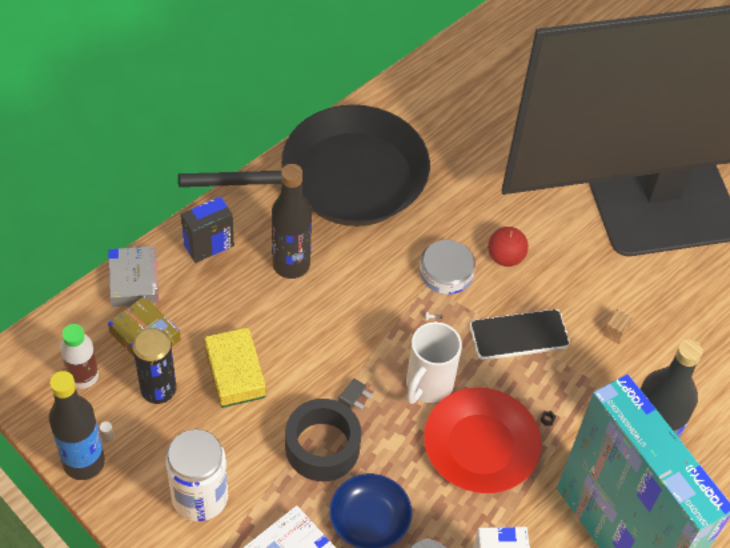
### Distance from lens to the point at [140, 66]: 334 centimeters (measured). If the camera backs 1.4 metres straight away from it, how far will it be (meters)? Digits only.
4.74

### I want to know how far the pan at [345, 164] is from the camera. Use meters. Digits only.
2.28

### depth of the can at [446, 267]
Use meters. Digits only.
2.13

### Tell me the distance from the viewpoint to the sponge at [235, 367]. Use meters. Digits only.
2.02

